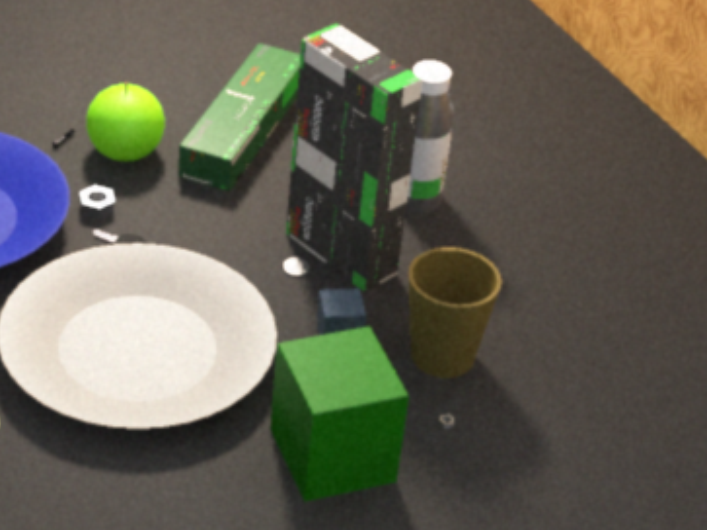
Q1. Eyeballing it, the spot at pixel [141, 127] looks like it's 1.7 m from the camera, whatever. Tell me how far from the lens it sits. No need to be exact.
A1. The spot at pixel [141, 127] sits 1.6 m from the camera.

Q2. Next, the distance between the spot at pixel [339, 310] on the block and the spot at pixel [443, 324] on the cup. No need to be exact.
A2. Measured point to point, the spot at pixel [339, 310] on the block and the spot at pixel [443, 324] on the cup are 0.1 m apart.

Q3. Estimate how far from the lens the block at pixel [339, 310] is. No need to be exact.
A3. Measured from the camera, the block at pixel [339, 310] is 1.5 m away.

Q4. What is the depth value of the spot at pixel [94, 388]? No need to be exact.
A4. The spot at pixel [94, 388] is at a depth of 1.4 m.

